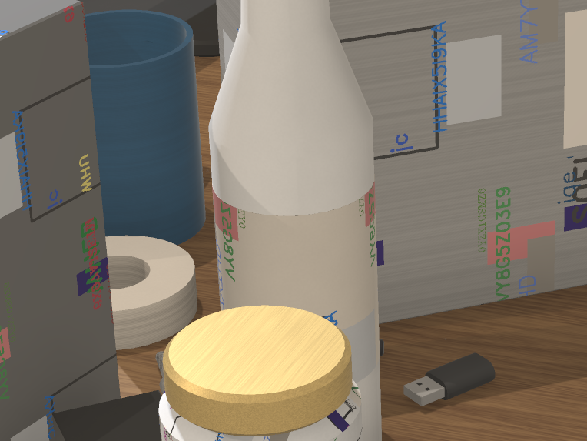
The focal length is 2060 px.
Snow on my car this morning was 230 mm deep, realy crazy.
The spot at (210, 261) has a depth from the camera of 956 mm.
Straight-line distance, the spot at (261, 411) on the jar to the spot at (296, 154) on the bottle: 129 mm.
